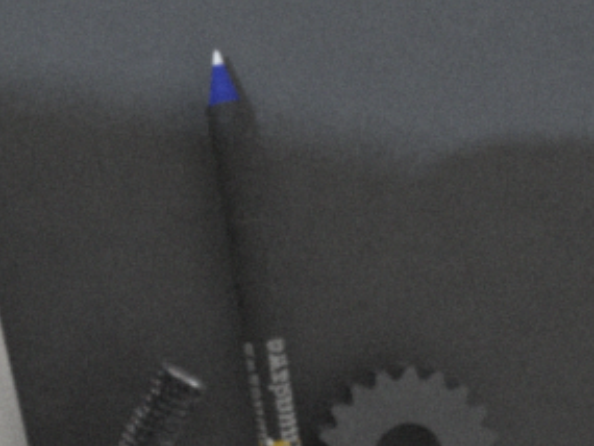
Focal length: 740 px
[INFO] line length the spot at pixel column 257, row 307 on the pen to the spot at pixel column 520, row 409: 66 millimeters
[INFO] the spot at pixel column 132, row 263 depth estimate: 166 millimeters
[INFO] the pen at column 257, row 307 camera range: 160 millimeters
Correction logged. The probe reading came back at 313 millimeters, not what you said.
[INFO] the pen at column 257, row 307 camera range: 313 millimeters
